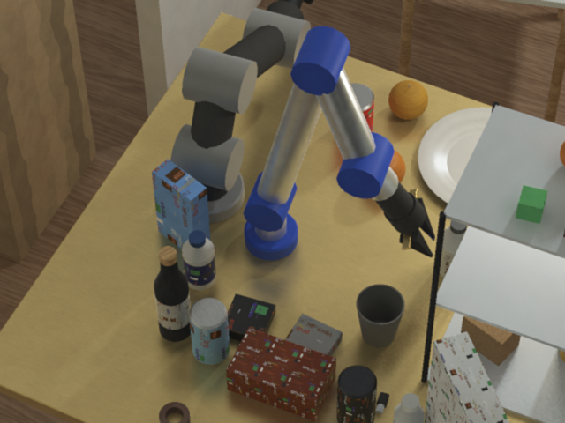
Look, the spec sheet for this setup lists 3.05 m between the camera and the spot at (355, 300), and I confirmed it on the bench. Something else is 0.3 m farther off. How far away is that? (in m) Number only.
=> 3.35
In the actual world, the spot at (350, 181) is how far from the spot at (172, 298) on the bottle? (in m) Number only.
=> 0.39
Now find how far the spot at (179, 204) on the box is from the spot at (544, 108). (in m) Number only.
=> 1.58
